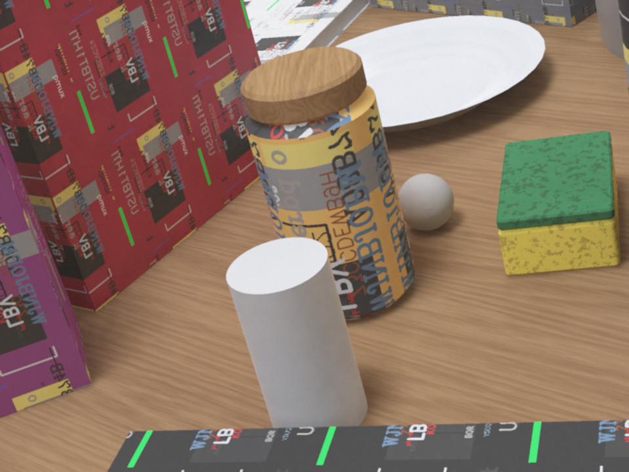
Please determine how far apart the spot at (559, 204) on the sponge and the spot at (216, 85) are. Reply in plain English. approx 24.1 cm
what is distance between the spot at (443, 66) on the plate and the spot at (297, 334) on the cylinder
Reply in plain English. The distance is about 40.5 cm.
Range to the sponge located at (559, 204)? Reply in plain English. 57.6 cm from the camera.
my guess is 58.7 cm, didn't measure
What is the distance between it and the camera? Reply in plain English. Somewhere near 57.6 cm.
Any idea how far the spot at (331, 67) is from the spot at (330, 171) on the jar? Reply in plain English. The distance is about 4.8 cm.
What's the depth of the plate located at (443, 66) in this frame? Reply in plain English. Close to 84.2 cm.
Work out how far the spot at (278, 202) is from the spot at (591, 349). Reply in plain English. Roughly 16 cm.
